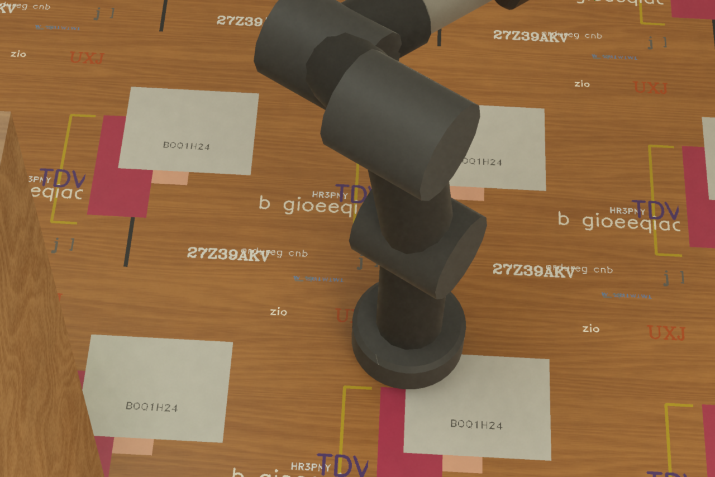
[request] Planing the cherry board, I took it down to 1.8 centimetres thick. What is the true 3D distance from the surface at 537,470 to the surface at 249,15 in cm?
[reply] 52 centimetres.
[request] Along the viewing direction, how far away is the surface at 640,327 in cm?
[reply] 132.5 centimetres.
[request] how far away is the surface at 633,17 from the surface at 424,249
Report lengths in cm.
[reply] 48.1 centimetres.
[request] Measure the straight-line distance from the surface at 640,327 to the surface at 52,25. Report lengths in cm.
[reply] 60.6 centimetres.
